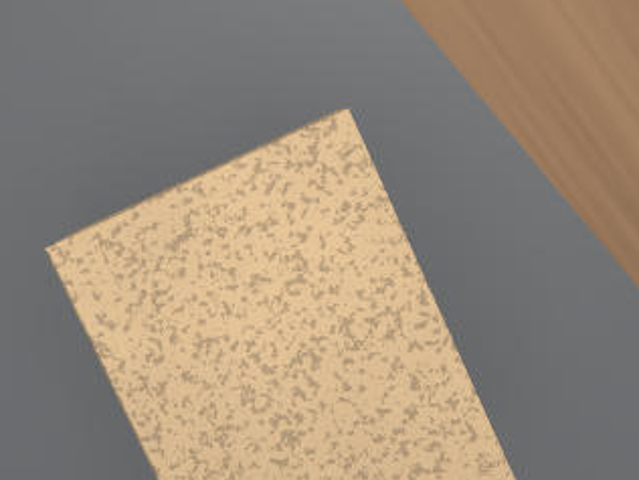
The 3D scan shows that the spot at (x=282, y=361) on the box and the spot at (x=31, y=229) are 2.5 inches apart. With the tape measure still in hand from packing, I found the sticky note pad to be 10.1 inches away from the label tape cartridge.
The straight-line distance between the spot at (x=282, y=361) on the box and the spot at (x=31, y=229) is 2.5 inches.
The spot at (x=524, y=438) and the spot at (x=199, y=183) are 3.7 inches apart.
